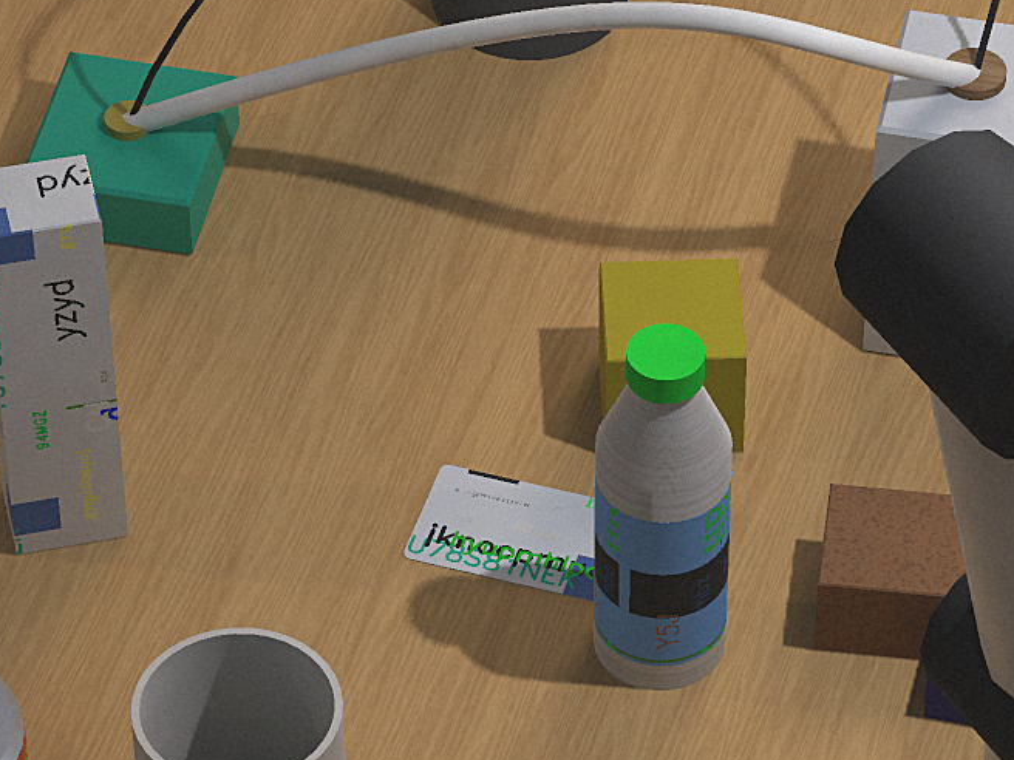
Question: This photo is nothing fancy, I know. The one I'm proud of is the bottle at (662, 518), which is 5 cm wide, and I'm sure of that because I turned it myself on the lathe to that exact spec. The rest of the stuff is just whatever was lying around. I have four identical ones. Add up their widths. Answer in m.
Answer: 0.2 m.

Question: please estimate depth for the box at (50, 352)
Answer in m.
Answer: Around 2.12 m.

